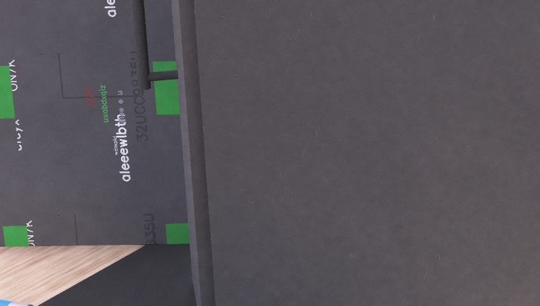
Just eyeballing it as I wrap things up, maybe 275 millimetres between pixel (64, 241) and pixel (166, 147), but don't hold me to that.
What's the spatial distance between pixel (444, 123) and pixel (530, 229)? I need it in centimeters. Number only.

10.1

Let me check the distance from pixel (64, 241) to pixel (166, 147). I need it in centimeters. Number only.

14.7

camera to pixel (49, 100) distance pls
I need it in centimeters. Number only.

153

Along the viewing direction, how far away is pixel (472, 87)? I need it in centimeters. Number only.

115.9

